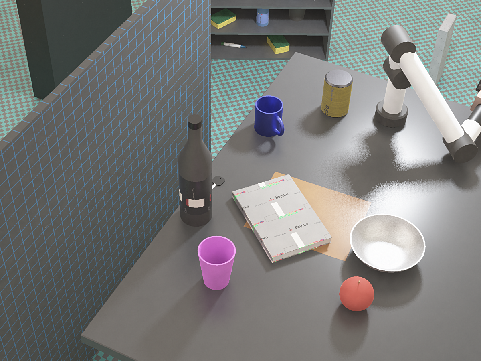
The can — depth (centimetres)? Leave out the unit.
221
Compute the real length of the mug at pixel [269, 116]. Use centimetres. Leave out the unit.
11
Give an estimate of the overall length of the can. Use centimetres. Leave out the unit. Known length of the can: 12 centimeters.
12
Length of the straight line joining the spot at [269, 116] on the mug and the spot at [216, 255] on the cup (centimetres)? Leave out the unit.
44
